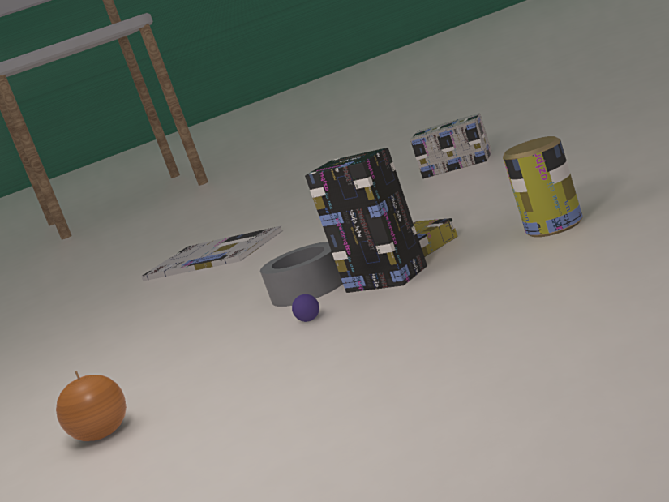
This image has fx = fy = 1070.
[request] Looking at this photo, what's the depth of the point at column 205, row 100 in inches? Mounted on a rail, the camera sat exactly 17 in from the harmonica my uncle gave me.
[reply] 188.3 in
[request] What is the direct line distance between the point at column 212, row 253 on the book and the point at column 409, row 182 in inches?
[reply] 14.8 in
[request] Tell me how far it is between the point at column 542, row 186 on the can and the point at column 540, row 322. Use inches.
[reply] 11.6 in
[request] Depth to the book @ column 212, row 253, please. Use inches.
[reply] 73.5 in
